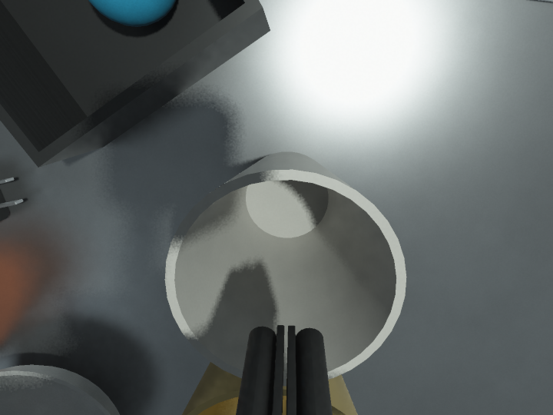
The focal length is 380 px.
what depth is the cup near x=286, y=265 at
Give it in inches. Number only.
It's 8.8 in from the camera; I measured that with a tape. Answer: 8.8
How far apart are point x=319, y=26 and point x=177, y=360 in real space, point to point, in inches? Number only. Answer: 9.9
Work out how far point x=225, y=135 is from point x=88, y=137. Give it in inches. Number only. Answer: 3.2
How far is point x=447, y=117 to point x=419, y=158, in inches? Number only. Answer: 1.1
